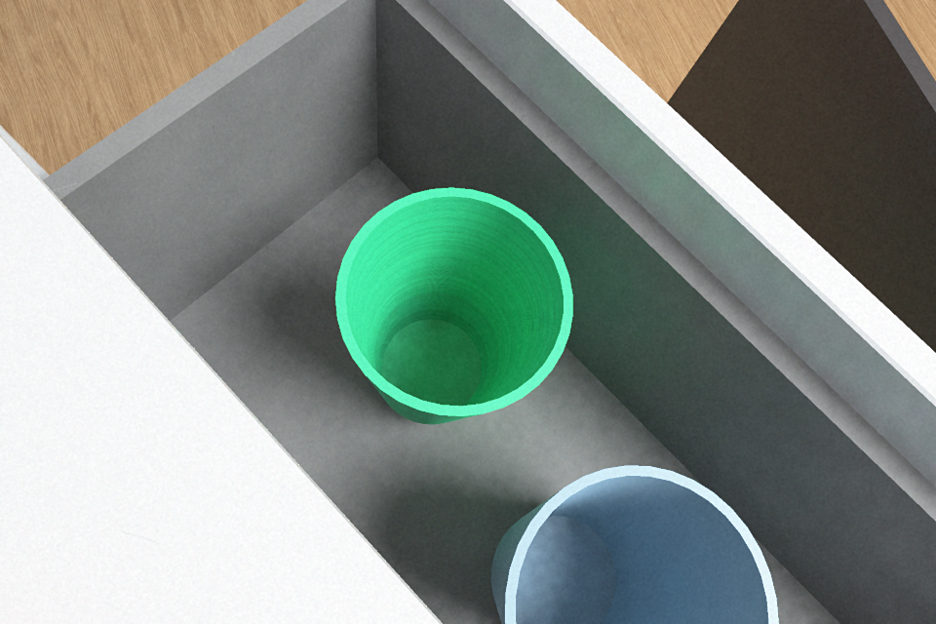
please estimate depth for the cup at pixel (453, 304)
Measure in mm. 302 mm.
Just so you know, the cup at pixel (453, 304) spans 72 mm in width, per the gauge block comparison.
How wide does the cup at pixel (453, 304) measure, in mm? 72 mm wide.
